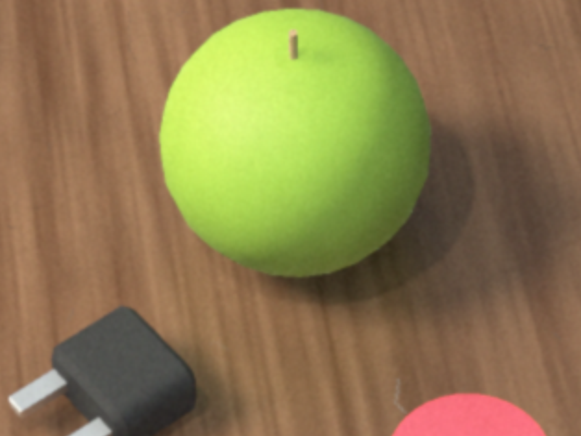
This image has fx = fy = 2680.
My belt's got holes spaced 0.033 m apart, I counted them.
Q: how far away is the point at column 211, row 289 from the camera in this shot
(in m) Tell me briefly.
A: Roughly 0.806 m from the viewpoint.
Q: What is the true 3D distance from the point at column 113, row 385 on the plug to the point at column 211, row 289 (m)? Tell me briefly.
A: Around 0.06 m.
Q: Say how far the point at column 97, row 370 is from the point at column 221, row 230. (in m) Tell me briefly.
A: Around 0.054 m.
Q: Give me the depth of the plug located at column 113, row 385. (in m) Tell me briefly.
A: 0.759 m from the camera.
